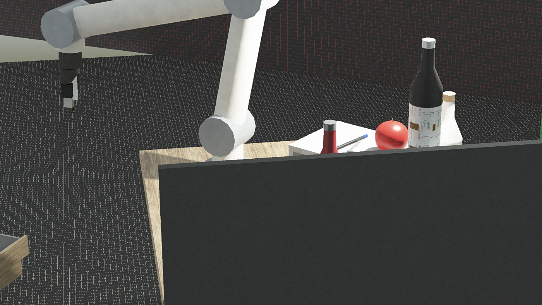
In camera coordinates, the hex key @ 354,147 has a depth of 2.89 meters.
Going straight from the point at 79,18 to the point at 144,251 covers 1.81 meters.
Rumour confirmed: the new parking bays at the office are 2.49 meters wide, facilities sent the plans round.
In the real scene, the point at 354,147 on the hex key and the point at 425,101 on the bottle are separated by 0.25 meters, point to point.
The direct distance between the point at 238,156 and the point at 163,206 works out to 0.96 meters.
